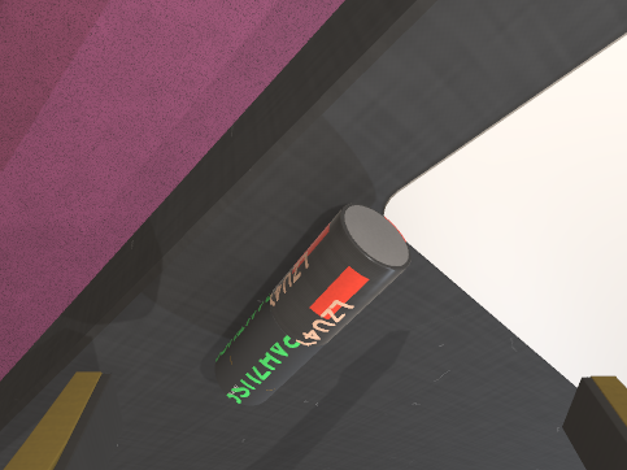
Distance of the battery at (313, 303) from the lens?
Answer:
117 mm.
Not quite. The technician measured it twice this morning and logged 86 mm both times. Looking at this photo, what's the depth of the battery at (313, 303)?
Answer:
86 mm.
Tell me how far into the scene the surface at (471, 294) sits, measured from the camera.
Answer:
116 mm.
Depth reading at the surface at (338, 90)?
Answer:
73 mm.
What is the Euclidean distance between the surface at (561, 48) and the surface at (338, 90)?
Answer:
34 mm.
